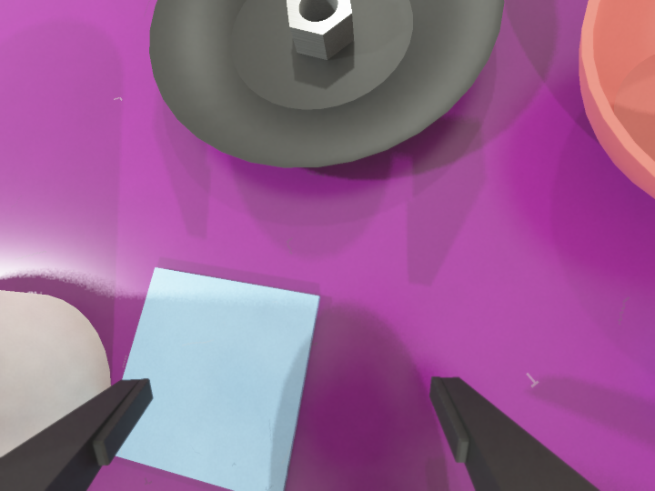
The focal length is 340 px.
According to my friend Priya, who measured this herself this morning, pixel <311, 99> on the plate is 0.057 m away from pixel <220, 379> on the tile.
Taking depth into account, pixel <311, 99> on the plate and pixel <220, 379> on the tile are 0.057 m apart.
